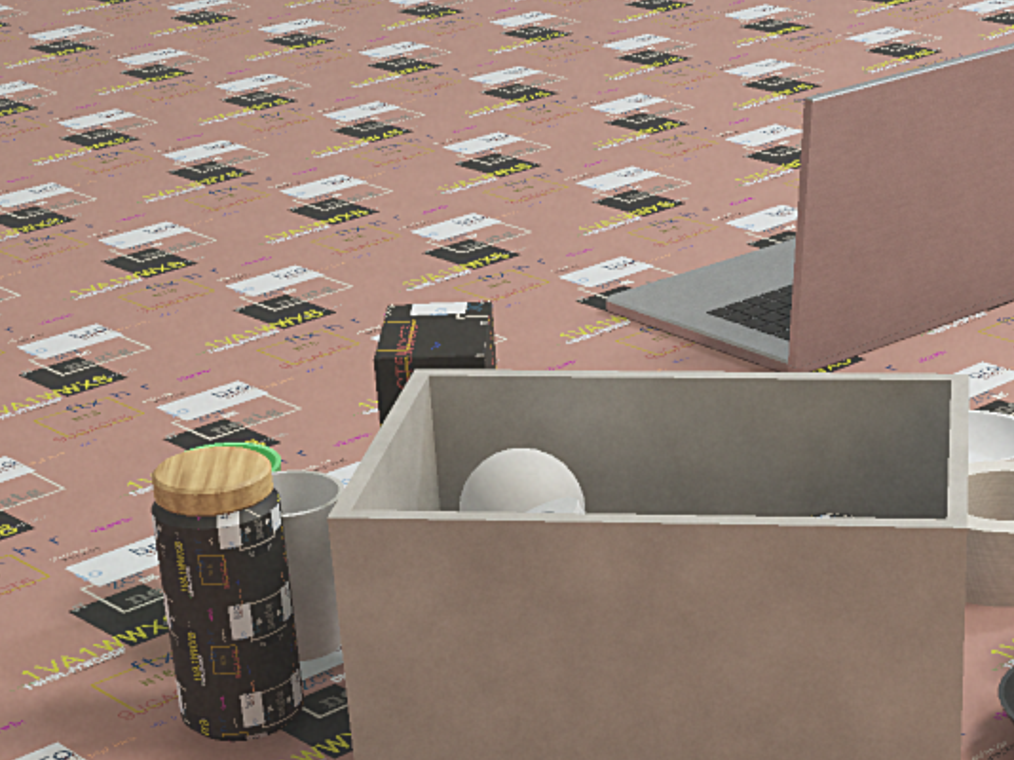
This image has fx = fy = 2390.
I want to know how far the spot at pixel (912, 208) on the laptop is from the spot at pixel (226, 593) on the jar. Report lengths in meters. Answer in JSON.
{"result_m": 0.72}
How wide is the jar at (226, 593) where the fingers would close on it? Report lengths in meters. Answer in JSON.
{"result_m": 0.06}
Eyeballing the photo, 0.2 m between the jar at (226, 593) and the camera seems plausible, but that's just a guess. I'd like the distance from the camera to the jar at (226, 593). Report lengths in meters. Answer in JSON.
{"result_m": 1.25}
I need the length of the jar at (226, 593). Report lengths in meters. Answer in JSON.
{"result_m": 0.16}
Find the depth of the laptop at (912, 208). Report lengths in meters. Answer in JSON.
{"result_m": 1.76}
